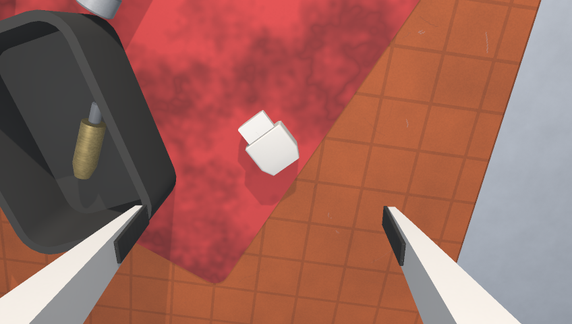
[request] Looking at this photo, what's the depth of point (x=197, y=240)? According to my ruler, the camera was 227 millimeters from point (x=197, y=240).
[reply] It's 227 millimeters away.
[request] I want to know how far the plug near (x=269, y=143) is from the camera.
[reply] Depth: 195 millimeters.
